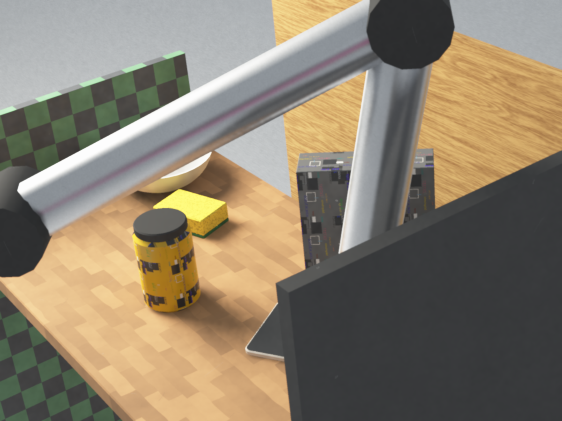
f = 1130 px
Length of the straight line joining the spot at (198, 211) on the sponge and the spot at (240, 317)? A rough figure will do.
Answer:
About 28 cm
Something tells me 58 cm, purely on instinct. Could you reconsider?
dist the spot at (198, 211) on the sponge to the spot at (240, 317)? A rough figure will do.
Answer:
About 28 cm
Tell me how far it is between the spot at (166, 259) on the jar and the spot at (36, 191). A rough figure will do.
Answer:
About 52 cm
